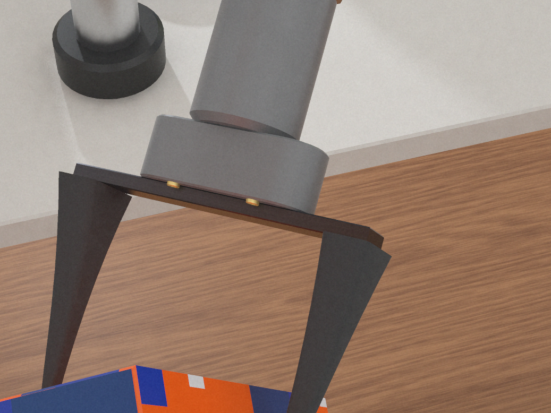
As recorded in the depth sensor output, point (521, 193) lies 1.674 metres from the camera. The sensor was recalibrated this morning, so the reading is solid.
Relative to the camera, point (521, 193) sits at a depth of 1.674 metres.
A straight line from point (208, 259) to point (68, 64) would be 0.784 metres long.
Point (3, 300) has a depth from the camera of 1.535 metres.
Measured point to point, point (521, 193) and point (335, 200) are 0.274 metres apart.
